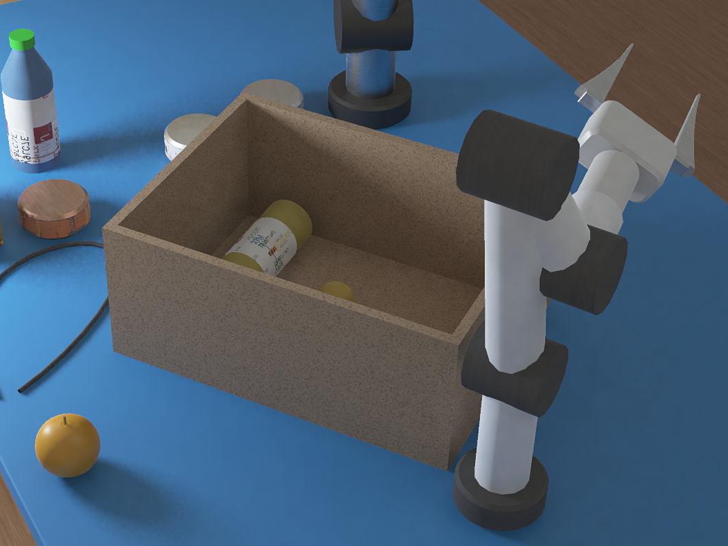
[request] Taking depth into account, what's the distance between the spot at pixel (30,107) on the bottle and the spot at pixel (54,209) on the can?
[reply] 0.15 m
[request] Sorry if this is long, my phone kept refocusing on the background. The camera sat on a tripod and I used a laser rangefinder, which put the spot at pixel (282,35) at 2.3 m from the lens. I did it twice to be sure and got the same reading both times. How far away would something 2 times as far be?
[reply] 4.6 m
